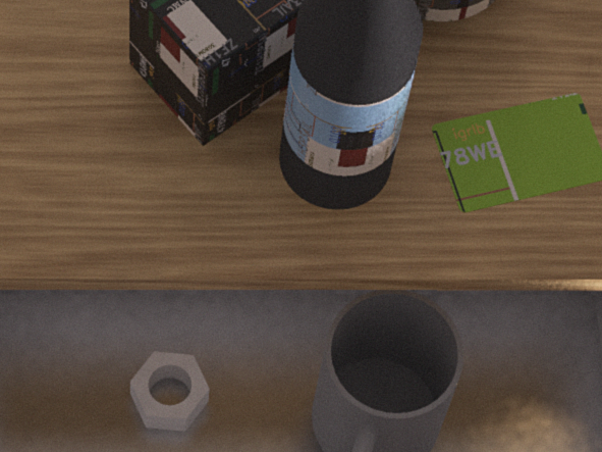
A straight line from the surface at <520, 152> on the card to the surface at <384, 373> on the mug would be 175 mm long.
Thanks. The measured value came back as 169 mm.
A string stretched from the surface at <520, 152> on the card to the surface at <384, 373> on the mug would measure 169 mm.
